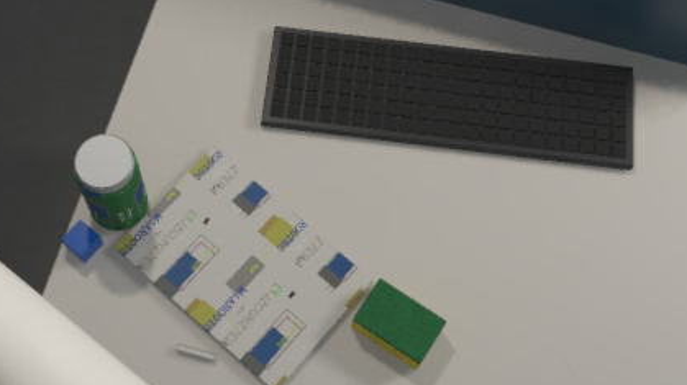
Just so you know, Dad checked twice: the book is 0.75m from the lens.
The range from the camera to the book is 0.75m.
